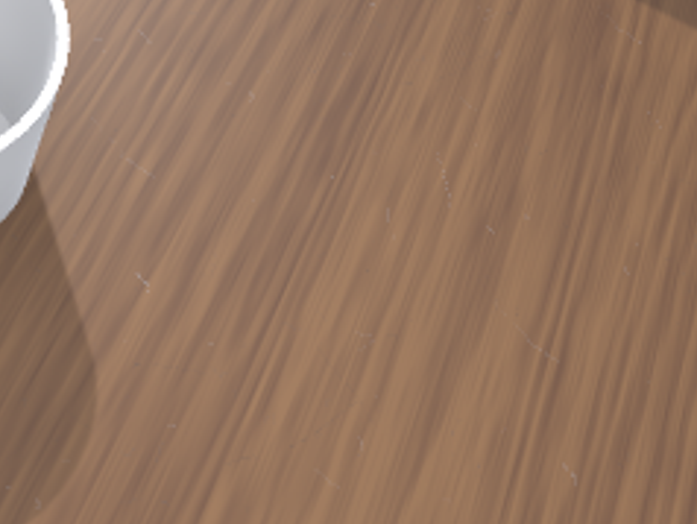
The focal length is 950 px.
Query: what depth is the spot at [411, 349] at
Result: Approximately 33.1 centimeters.
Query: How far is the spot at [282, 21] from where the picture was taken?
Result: Approximately 36.7 centimeters.
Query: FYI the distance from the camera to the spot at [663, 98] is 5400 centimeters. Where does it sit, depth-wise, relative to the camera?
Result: Roughly 40.3 centimeters. The 5400 centimeters figure must have the wrong number or unit.
